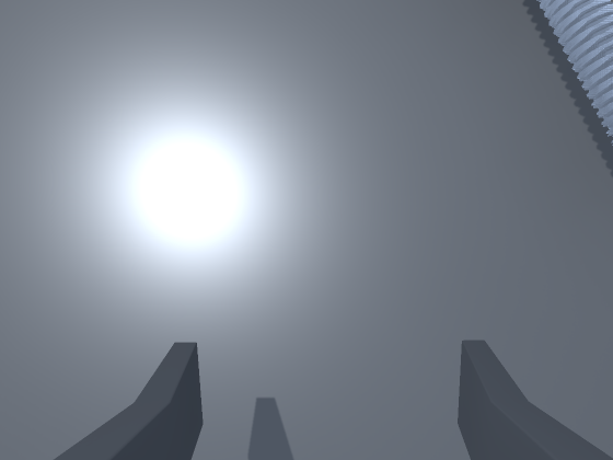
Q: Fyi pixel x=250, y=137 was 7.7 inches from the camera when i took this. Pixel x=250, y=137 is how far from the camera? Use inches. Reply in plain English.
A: The z-distance from the camera to pixel x=250, y=137 is 7.7 inches.
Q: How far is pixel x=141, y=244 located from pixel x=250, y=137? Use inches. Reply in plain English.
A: Pixel x=141, y=244 and pixel x=250, y=137 are 1.9 inches apart.
